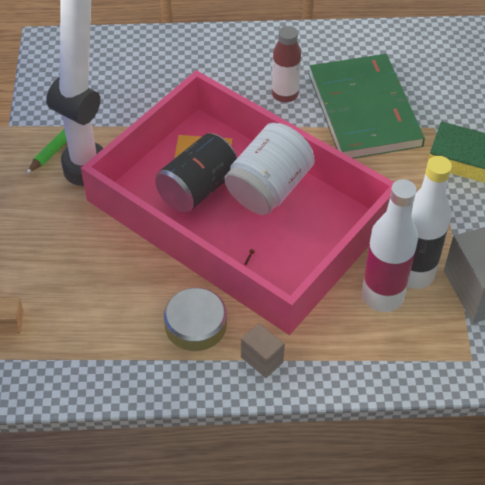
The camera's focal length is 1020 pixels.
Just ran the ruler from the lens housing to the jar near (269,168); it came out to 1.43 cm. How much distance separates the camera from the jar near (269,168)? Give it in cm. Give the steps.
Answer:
1.43 cm can't be right, so I'll go by the picture.
Real size ≈ 12.9 cm
Endpoints: (239, 202), (299, 134)
Size in the image = √((299 - 239)² + (202 - 134)²) = 91 px
Depth = focal length · real size / size in the image = 1020 · 12.9 / 91 = 144.6 cm
